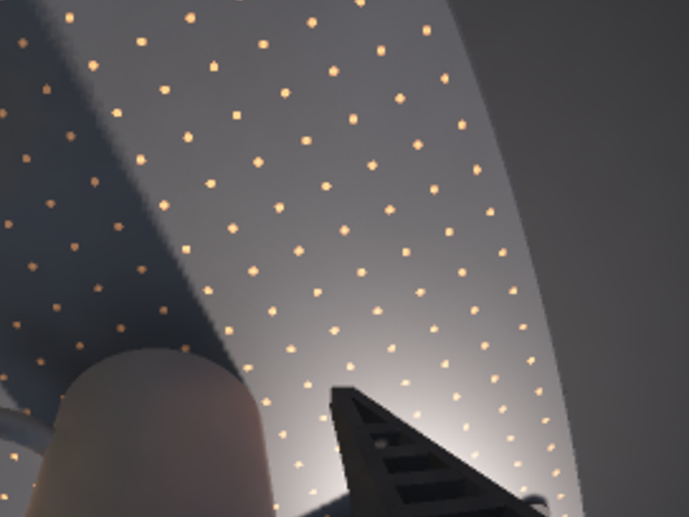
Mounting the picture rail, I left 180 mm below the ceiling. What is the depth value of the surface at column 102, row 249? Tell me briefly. The range from the camera to the surface at column 102, row 249 is 190 mm.
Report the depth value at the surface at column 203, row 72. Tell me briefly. The range from the camera to the surface at column 203, row 72 is 178 mm.
